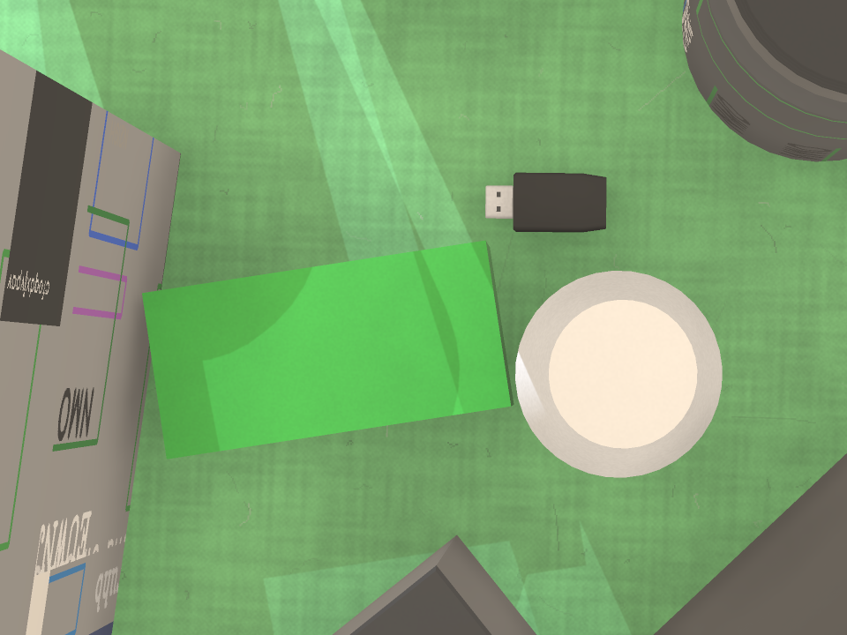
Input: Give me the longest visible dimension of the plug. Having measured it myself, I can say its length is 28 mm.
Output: 28 mm, going by the figure you gave.
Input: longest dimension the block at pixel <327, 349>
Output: 78 mm.
